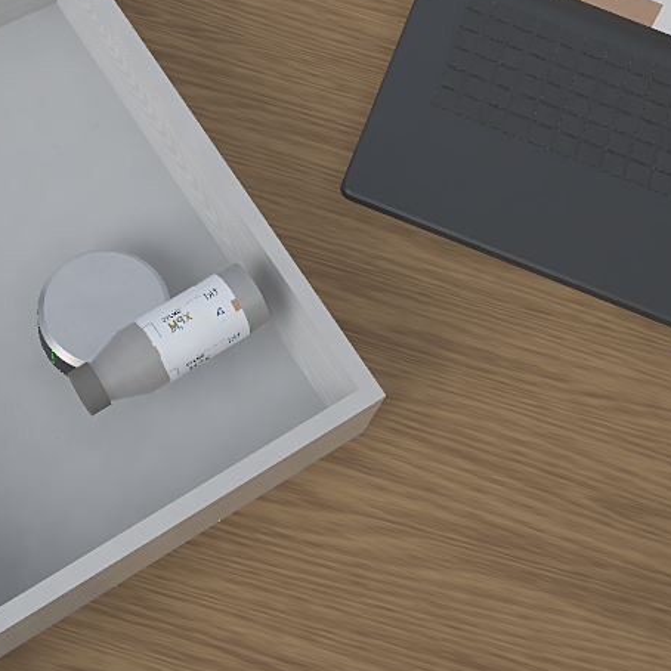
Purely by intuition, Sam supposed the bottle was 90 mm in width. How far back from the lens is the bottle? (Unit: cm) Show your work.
Actual size ≈ 4.2 cm
Opposite edges: (150, 312), (185, 372)
Apparent size = √((185 − 150)² + (372 − 312)²) = 69 px
Focal length ≈ 1330 px
Distance = focal length × actual size / apparent size = 1330 × 4.2 / 69 = 81.0 cm
